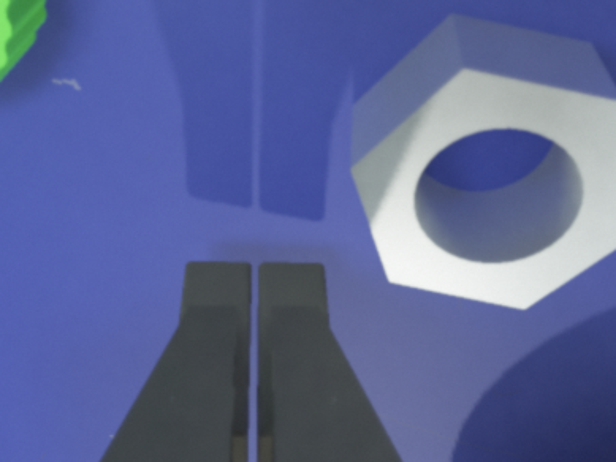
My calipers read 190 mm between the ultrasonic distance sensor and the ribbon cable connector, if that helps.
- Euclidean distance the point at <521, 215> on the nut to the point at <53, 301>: 80 mm
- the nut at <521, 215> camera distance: 112 mm
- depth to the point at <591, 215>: 101 mm
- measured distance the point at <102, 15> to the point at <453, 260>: 58 mm
